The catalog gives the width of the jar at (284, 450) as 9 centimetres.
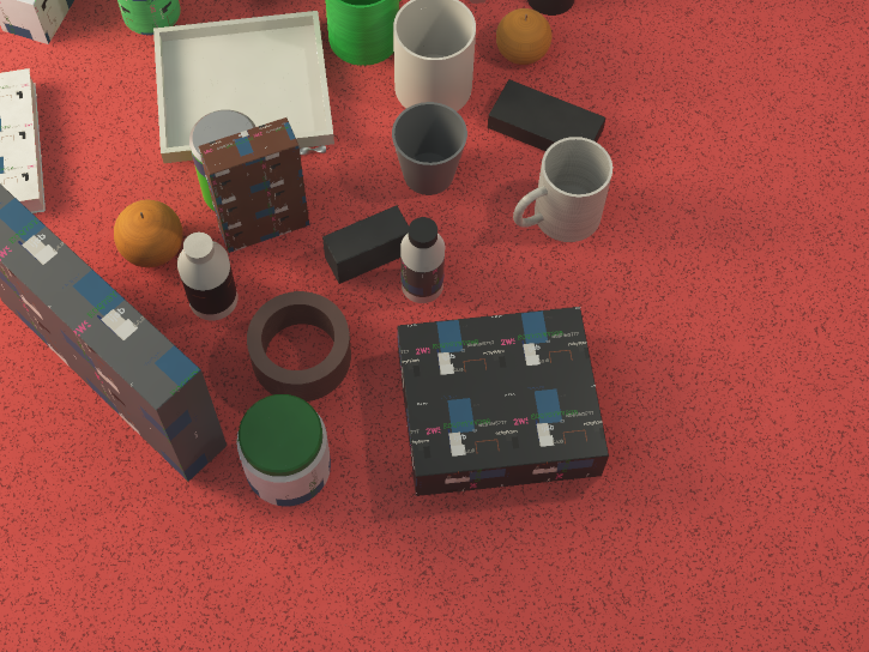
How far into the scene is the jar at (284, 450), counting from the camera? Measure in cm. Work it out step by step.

Physical size ≈ 9.0 cm (your figure)
Edge pixels: (241, 460), (326, 439)
Apparent size = √((326 − 241)² + (460 − 439)²) = 88 px
Focal length ≈ 1360 px
Distance = focal length × physical size / apparent size = 1360 × 9.0 / 88 = 139.1 cm
